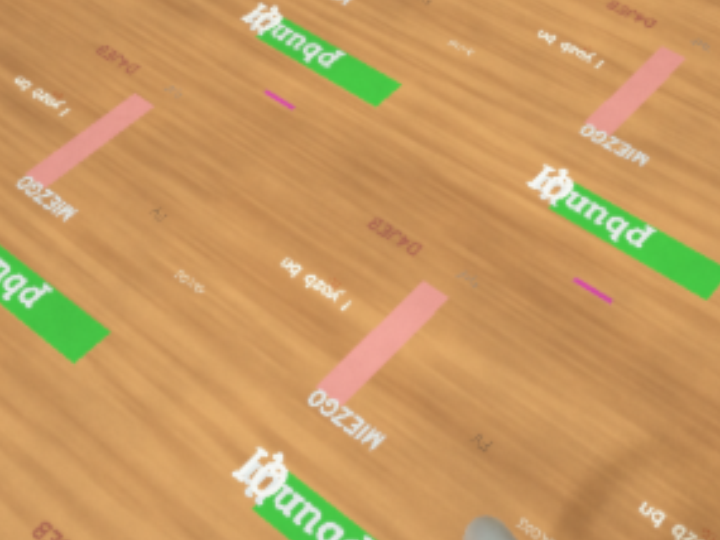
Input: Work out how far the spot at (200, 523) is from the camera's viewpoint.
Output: Approximately 37.7 centimetres.
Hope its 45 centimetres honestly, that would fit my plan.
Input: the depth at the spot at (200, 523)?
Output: Approximately 37.7 centimetres.
